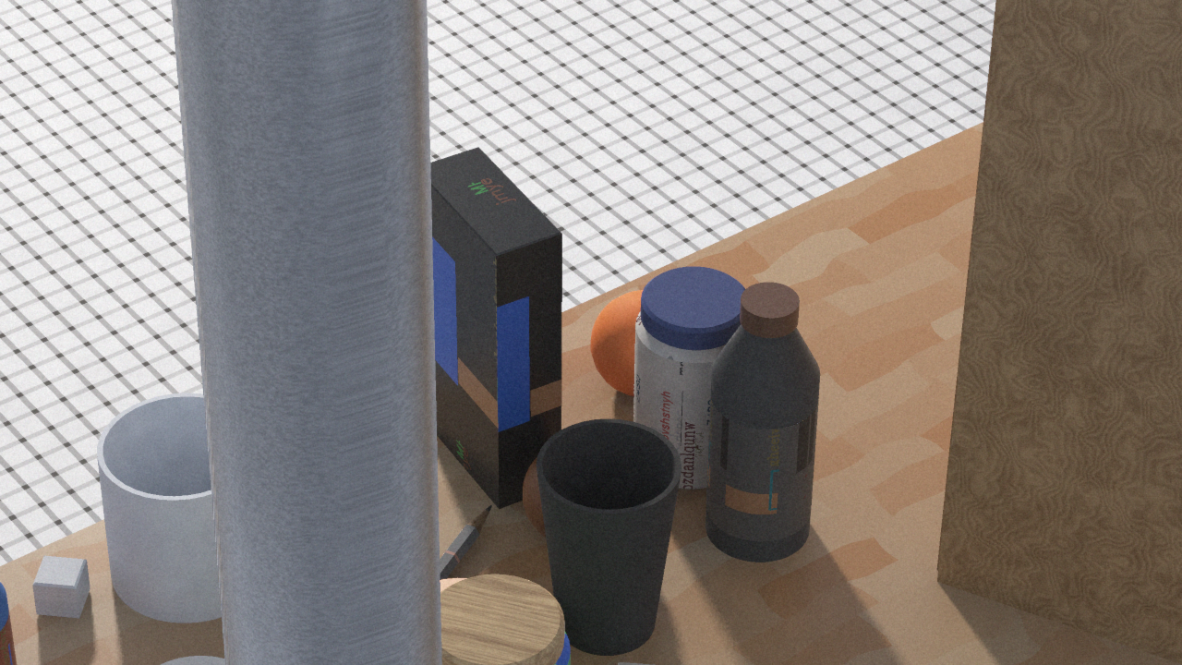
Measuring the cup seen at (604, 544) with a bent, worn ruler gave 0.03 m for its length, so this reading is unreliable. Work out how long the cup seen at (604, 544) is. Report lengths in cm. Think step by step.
Depth ≈ 162.5 cm
Opposite edges: (602, 419), (633, 650)
Size in pixels = √((633 - 602)² + (650 - 419)²) = 233 px
Focal length ≈ 3180 px
True size = depth · size in pixels / focal length = 162.5 · 233 / 3180 = 11.9 cm
